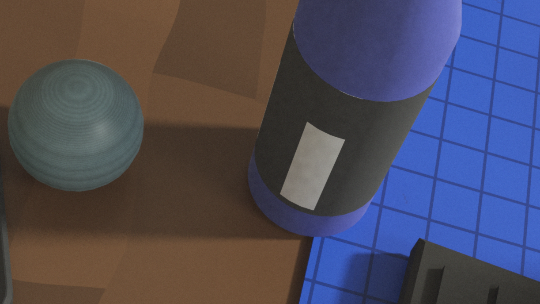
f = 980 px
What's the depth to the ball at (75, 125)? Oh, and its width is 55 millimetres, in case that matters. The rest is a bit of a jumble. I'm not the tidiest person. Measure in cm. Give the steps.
Physical size = 5.5 cm (from the question)
Endpoints: (7, 125), (143, 125)
Size in the image = 143 - 7 = 136 px
Depth = focal length · physical size / size in the image = 980 · 5.5 / 136 = 39.6 cm
